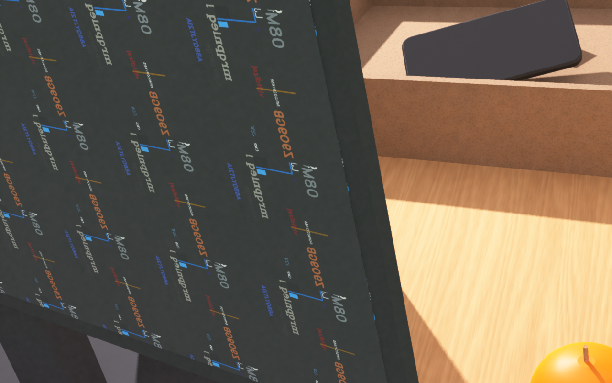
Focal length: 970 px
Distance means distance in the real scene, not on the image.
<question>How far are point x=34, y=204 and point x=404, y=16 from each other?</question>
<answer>66.3 cm</answer>
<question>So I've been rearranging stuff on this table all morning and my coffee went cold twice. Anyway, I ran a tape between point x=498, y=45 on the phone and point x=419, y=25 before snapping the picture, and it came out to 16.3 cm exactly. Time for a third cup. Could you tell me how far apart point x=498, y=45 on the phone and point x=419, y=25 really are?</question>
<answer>I get 16.3 cm.</answer>
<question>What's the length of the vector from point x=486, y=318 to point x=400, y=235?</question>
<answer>11.3 cm</answer>
